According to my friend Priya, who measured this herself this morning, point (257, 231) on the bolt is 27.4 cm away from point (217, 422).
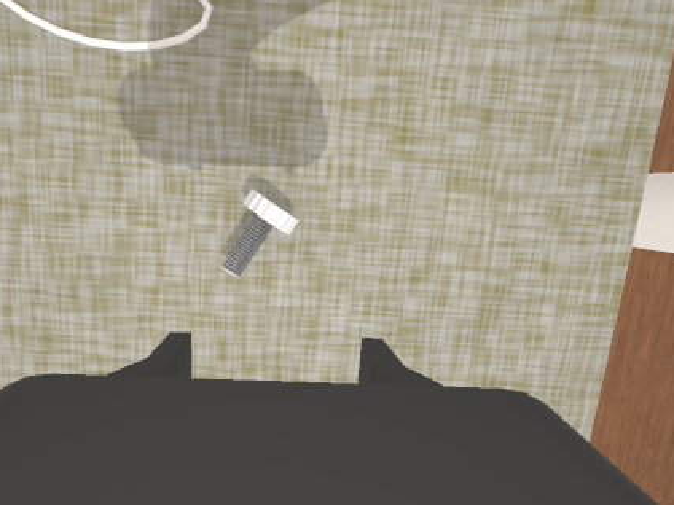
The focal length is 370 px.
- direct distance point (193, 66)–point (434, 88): 23.2 cm
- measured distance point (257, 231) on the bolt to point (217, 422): 27.4 cm
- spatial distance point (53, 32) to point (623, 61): 54.1 cm
